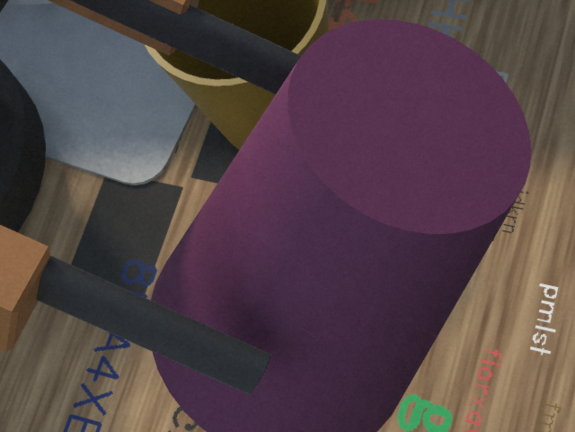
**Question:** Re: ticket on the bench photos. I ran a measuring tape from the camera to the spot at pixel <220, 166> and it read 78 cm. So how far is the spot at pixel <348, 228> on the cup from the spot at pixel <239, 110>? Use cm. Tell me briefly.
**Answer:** 40.9 cm

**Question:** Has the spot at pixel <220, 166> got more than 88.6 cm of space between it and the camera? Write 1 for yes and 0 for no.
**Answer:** 0

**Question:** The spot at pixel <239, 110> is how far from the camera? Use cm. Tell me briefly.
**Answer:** 69.1 cm from the camera.

